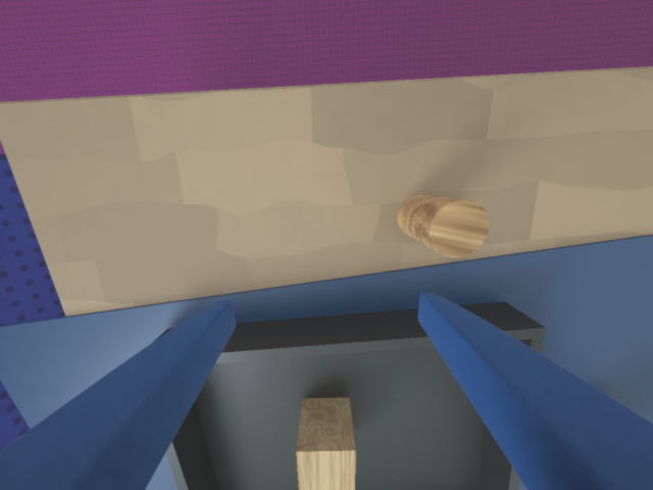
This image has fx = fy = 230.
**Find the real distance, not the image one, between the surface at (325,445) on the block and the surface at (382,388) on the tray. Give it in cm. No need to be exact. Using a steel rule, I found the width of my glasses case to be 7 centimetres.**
~6 centimetres

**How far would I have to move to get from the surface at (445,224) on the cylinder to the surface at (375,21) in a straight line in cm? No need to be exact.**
That's roughly 98 centimetres.

